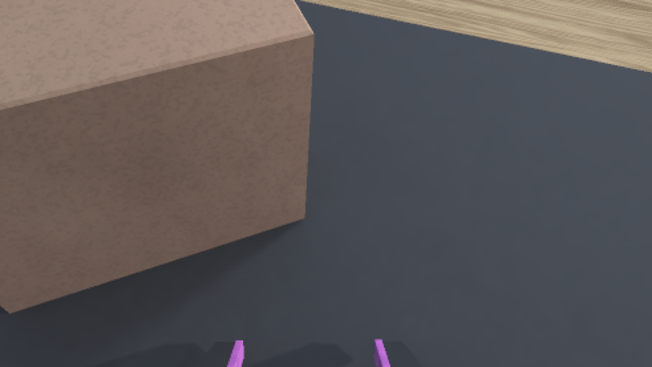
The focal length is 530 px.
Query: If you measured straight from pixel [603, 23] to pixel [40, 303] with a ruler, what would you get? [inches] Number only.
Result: 64.5
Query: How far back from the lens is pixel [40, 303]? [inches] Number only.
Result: 6.4
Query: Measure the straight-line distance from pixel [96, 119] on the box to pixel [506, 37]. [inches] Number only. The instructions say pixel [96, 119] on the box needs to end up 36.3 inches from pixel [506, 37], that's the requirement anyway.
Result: 57.7
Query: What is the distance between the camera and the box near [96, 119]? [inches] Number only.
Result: 4.4
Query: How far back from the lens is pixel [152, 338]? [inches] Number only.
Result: 6.2
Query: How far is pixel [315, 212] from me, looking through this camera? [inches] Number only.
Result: 7.3
